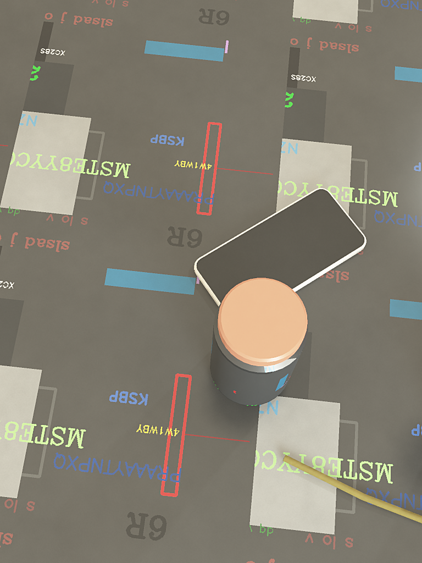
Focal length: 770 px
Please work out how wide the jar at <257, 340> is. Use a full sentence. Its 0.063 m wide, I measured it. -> For the jar at <257, 340>, the width is 0.063 m.
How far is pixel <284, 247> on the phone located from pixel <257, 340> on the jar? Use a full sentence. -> The vector from pixel <284, 247> on the phone to pixel <257, 340> on the jar has a length of 0.171 m.
